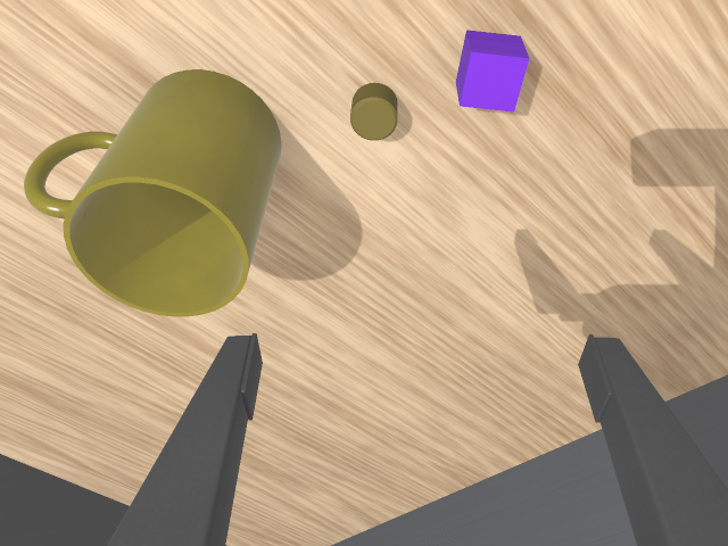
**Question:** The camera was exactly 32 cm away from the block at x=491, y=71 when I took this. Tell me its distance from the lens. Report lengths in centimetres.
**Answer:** 32cm

